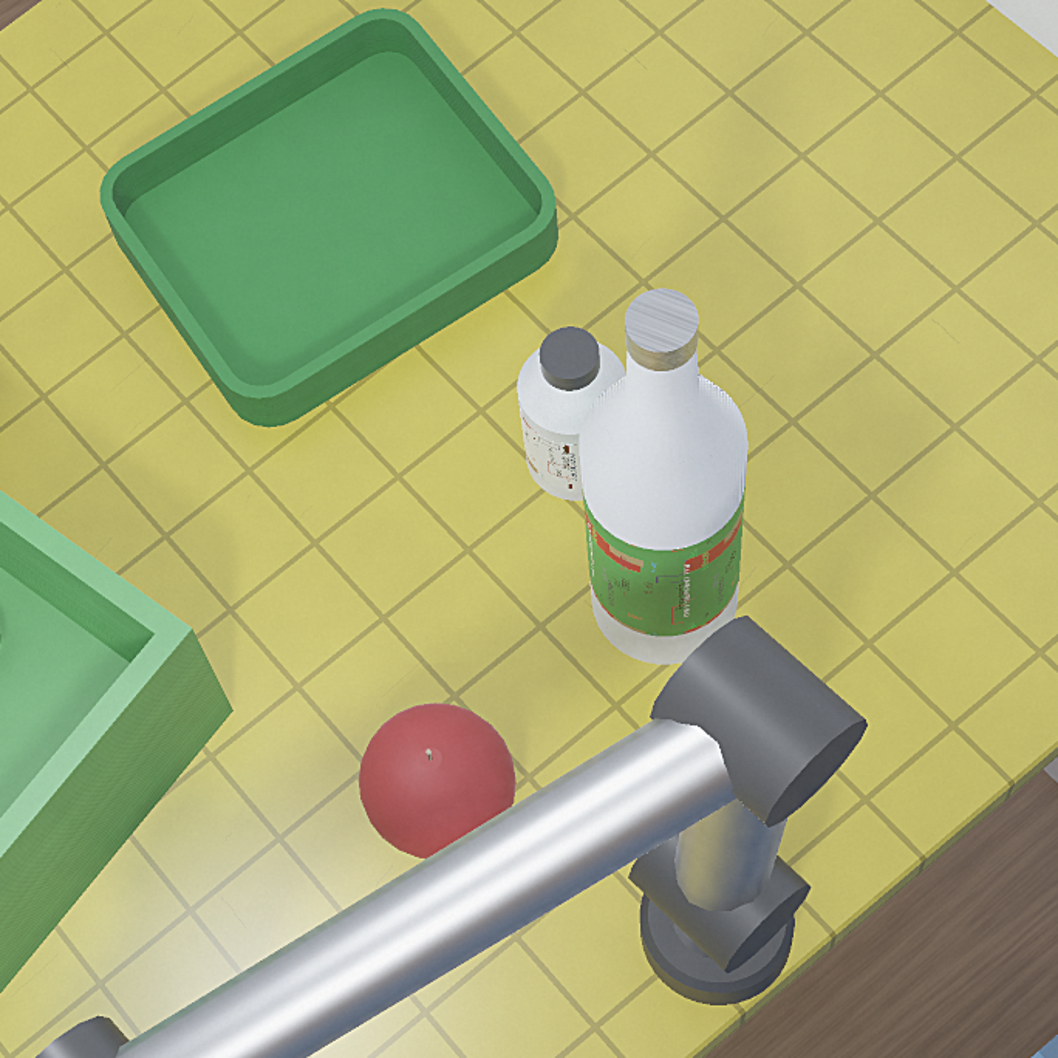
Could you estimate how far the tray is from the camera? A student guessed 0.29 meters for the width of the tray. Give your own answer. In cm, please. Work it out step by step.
Real size ≈ 21.9 cm
Edges: (167, 315), (491, 113)
Size in the image = √((491 − 167)² + (315 − 113)²) = 382 px
Focal length ≈ 2340 px
Distance = focal length × real size / size in the image = 2340 × 21.9 / 382 = 134.2 cm
